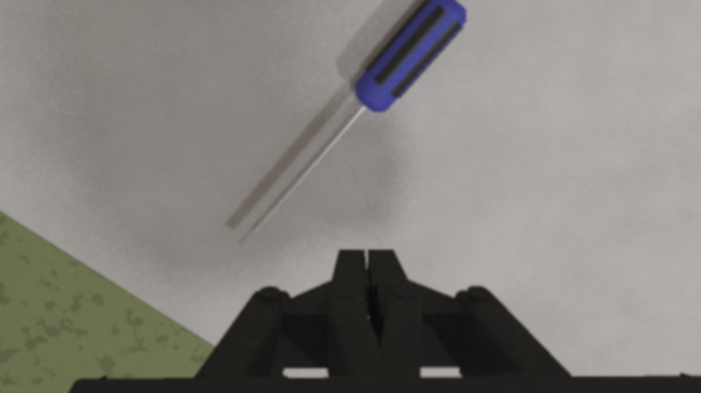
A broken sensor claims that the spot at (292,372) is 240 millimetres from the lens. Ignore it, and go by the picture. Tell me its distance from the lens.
316 millimetres
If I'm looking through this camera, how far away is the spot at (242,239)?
276 millimetres
